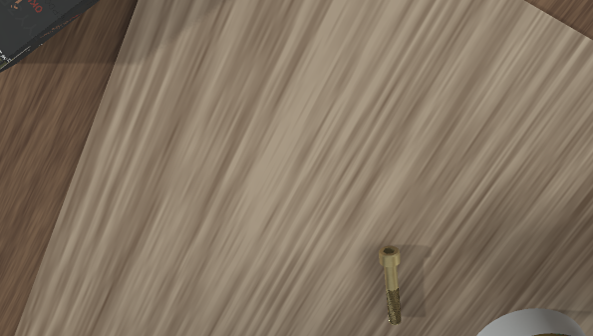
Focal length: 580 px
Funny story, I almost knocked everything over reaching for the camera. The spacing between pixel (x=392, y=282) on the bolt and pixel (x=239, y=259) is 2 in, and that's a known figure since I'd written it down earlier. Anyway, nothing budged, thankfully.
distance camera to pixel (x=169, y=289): 8 in
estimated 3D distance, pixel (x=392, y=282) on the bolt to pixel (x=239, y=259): 2 in
